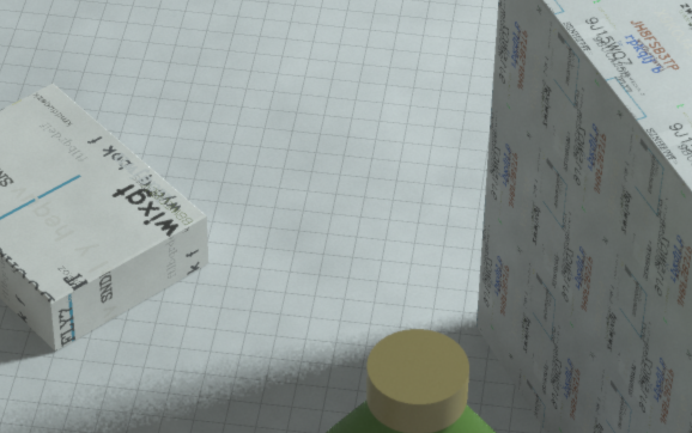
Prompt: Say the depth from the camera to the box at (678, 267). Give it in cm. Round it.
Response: 81 cm

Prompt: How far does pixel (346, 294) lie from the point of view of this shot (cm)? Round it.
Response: 102 cm

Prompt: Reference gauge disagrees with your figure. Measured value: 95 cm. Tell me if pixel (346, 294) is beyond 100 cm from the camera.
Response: no

